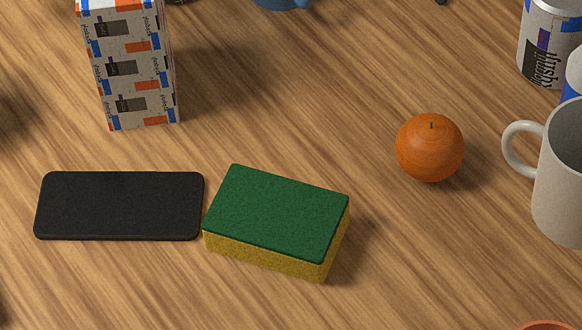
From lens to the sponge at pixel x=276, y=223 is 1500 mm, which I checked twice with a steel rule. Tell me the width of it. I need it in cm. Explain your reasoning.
Depth = 150.0 cm, as given
Edges: (261, 266), (288, 178)
Size in pixels = sqrt((288 - 261)**2 + (266 - 178)**2) = 92 px
Focal length ~ 1220 px
Real size = depth * size in pixels / focal length = 150.0 * 92 / 1220 = 11.3 cm
